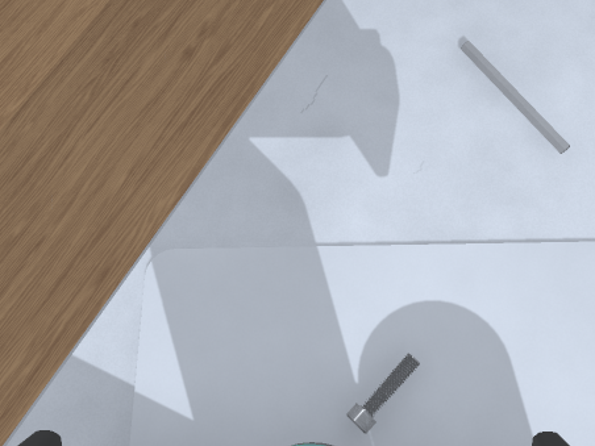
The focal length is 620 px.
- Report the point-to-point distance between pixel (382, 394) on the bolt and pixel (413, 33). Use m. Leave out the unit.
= 0.15
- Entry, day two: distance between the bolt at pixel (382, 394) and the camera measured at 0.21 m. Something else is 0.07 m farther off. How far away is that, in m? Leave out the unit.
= 0.28
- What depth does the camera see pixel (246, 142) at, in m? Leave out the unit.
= 0.25
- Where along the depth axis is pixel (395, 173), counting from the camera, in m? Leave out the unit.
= 0.24
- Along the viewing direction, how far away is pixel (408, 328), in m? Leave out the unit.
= 0.22
